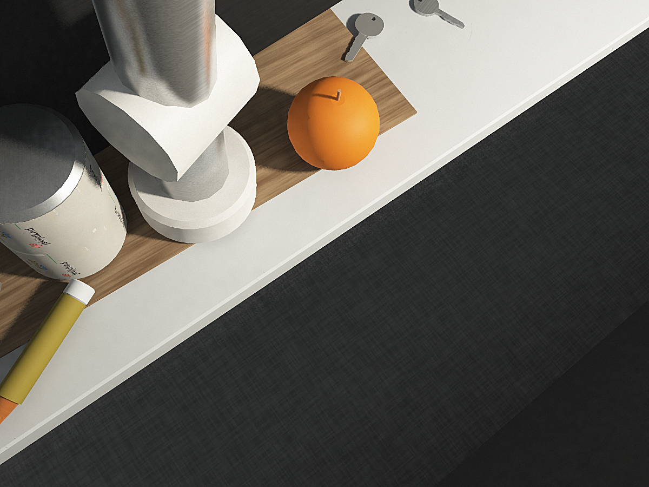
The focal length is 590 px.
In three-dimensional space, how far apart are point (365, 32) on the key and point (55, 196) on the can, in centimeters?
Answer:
30.3 cm
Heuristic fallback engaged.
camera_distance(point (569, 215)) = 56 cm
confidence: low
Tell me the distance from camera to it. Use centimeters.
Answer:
134.8 cm
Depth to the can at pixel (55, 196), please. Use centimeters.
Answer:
31.3 cm
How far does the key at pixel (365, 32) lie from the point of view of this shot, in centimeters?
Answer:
50.2 cm
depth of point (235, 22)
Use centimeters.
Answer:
43.7 cm
